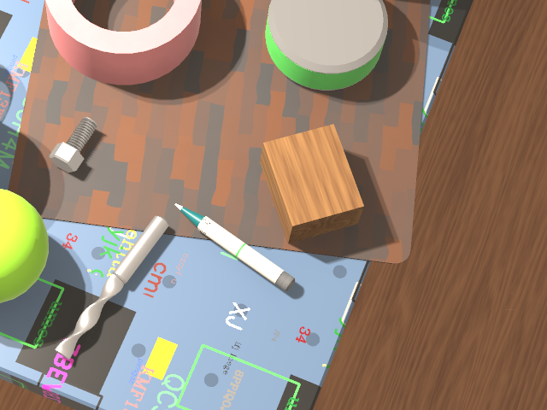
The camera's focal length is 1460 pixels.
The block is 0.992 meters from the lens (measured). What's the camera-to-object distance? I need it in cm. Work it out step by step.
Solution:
Distance from the camera ≈ 99.2 cm (your figure)
So the depth is 99.2 cm.
